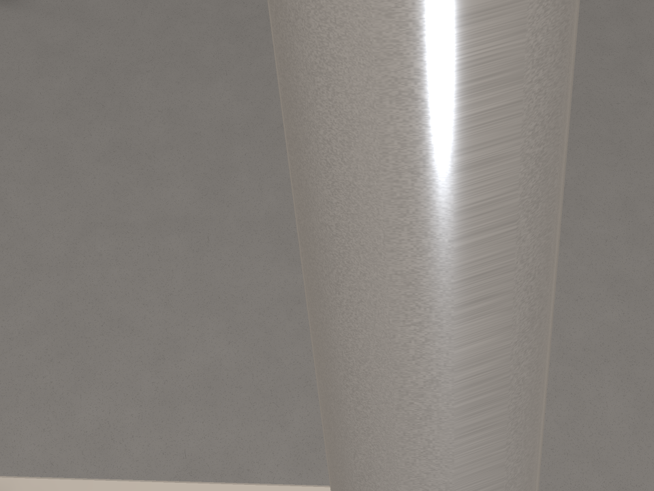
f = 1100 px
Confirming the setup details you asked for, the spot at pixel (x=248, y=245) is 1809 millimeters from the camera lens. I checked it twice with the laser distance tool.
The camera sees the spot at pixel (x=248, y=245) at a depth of 1809 millimeters.
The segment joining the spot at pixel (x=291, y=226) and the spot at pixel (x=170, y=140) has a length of 289 millimeters.
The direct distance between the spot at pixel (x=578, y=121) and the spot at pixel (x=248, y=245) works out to 645 millimeters.
